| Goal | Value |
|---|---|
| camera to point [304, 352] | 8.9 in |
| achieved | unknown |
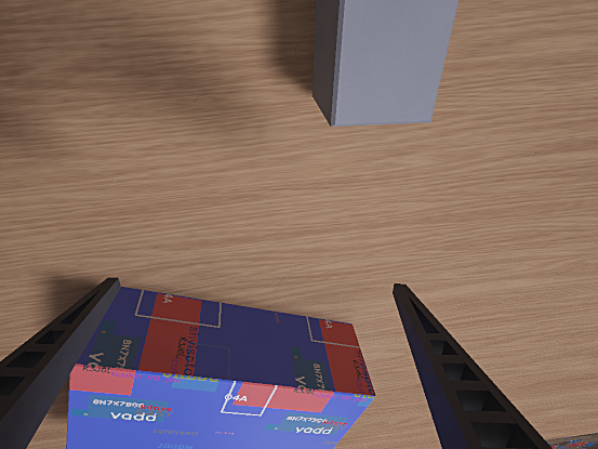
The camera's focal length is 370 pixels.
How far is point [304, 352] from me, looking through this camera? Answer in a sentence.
Relative to the camera, point [304, 352] sits at a depth of 9.7 in.
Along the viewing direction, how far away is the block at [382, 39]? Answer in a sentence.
The block at [382, 39] sits 5.1 in from the camera.
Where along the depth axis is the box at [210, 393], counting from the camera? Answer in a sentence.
The z-distance from the camera to the box at [210, 393] is 8.4 in.
